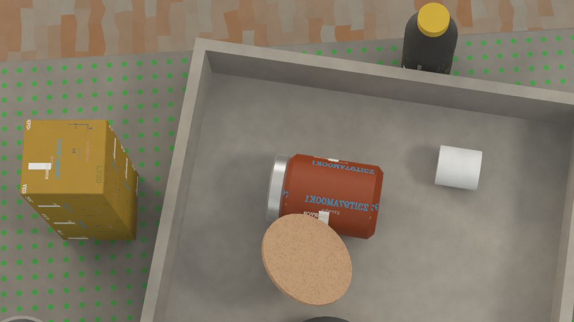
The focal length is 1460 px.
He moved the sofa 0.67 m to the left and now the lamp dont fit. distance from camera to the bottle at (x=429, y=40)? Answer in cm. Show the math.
Physical size: about 5.1 cm
Edges: (404, 33), (456, 41)
Size in pixels = sqrt((456 - 404)^2 + (41 - 33)^2) = 53 px
Distance = focal length * physical size / size in pixels = 1460 * 5.1 / 53 = 140.5 cm
